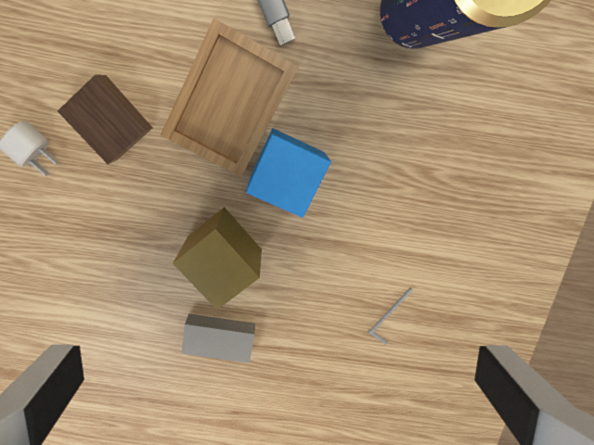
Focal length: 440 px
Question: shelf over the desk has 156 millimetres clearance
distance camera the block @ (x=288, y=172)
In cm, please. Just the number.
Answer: 30.4

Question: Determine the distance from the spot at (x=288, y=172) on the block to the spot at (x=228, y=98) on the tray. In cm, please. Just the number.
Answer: 7.8

